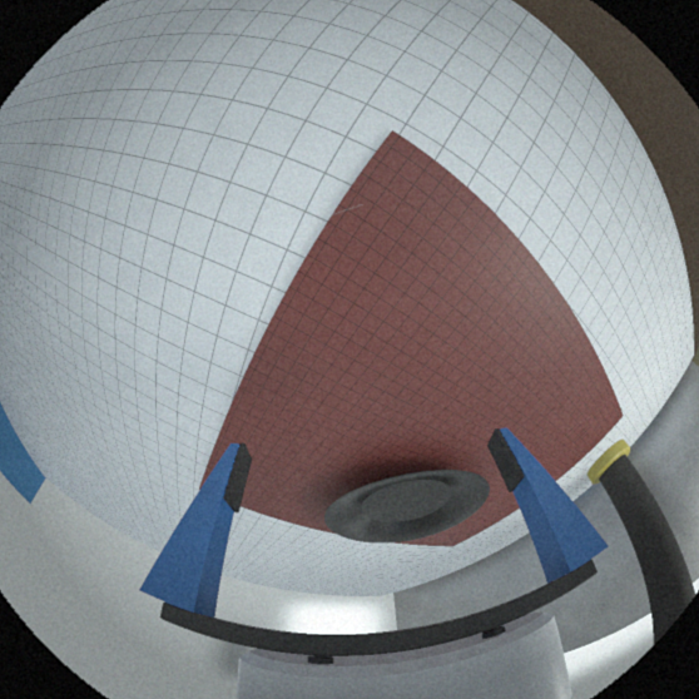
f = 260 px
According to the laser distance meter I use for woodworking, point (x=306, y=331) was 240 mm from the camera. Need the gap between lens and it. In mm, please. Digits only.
240
